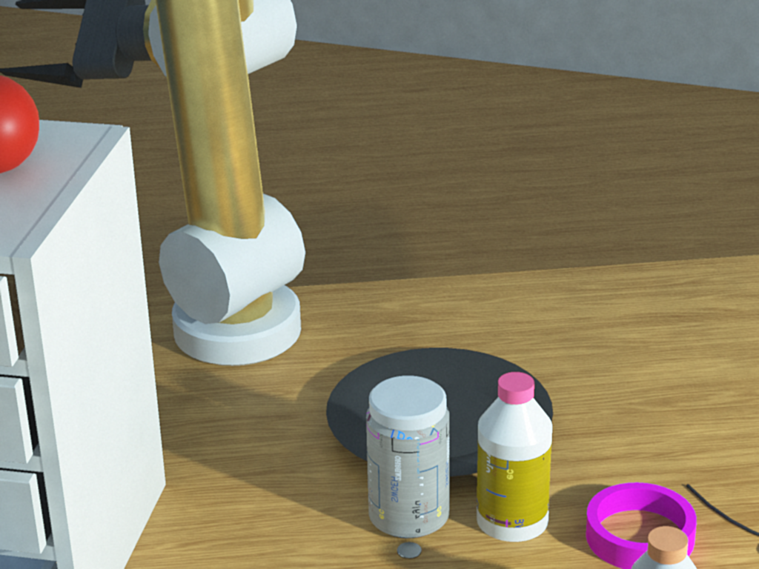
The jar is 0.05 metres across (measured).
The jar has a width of 0.05 metres.
